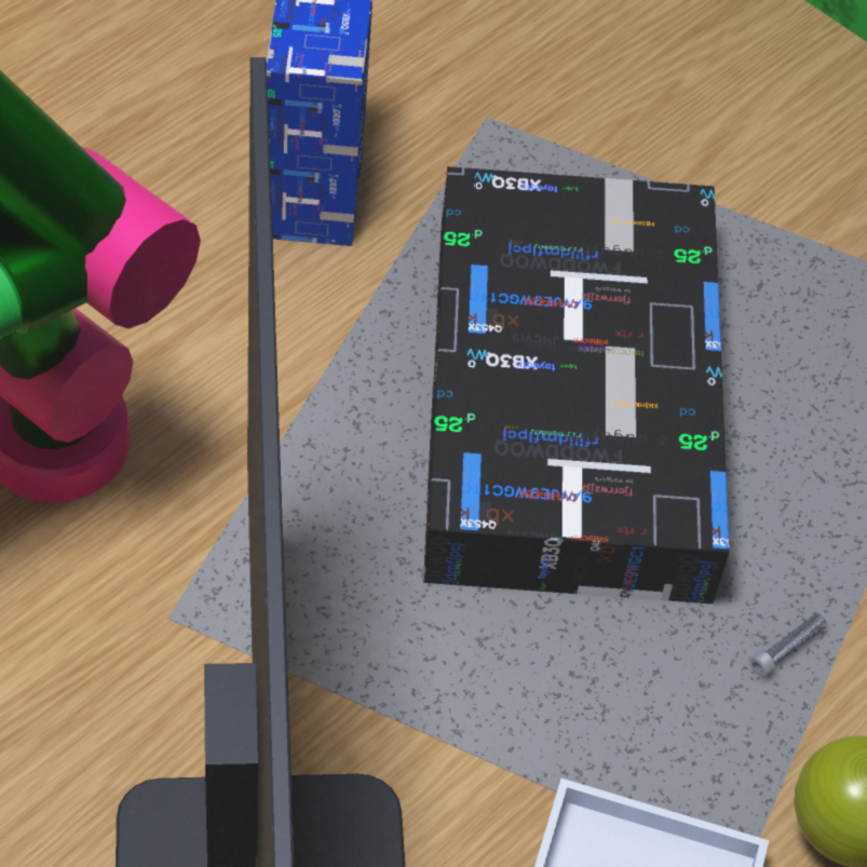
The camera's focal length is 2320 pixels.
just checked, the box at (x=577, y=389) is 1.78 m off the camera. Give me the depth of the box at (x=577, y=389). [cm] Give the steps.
Distance = 178.0 cm (your figure)
No estimate is needed, so the answer is 178.0 cm.
